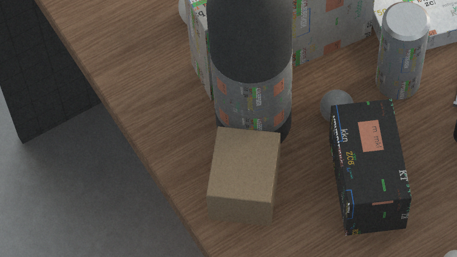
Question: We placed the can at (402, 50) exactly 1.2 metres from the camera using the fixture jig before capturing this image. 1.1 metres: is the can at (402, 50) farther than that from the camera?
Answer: Yes.

